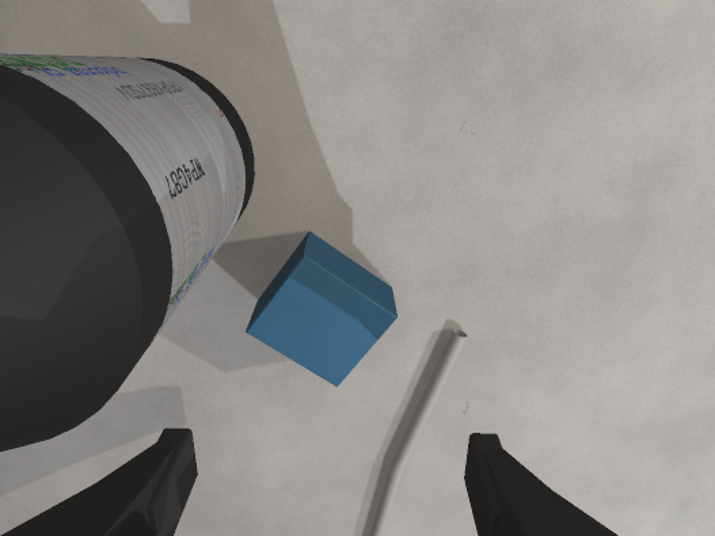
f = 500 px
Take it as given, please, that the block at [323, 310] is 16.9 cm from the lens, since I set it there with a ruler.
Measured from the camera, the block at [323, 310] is 16.9 cm away.
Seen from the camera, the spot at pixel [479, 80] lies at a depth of 16.5 cm.
